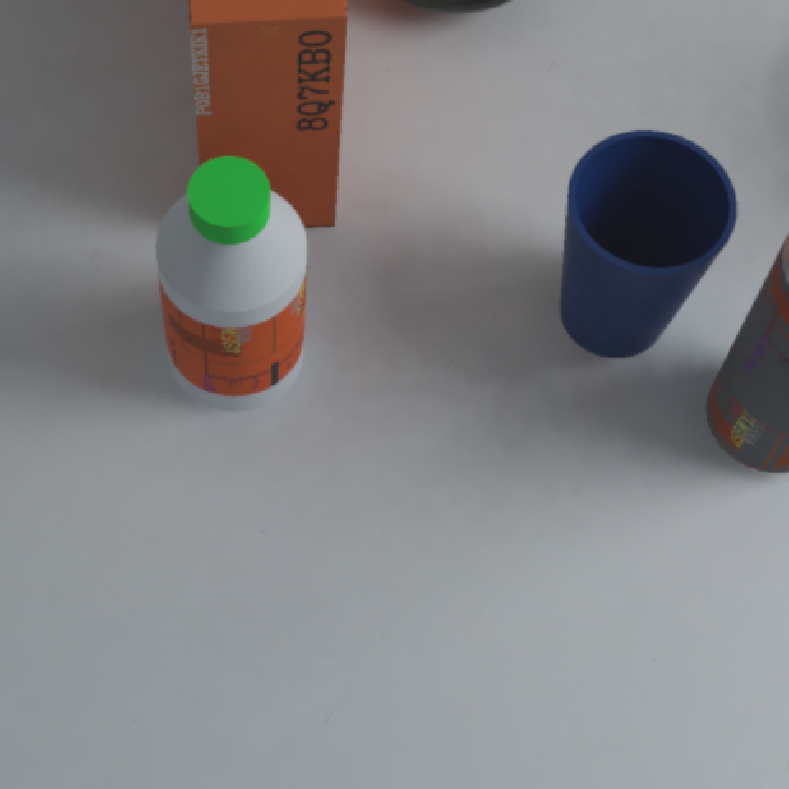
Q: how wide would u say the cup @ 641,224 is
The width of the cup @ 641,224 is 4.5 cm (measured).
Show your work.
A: Actual size = 4.5 cm (given)
No estimate is needed, so the answer is 4.5 cm.
